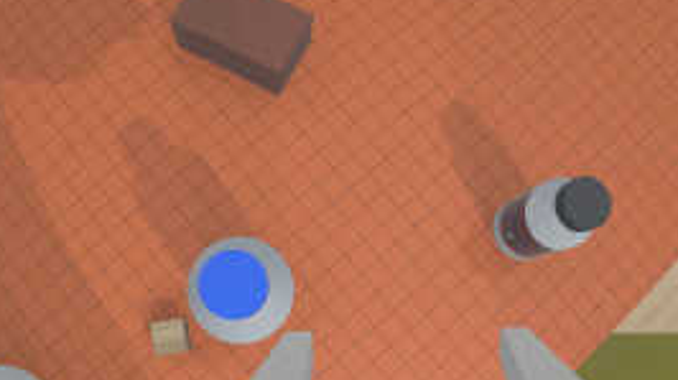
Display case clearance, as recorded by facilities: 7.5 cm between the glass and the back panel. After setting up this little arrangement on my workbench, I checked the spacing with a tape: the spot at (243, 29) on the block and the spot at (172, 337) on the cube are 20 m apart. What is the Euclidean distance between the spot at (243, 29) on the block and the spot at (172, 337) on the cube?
About 20 cm, going by the photo. Is 20 m a typo?
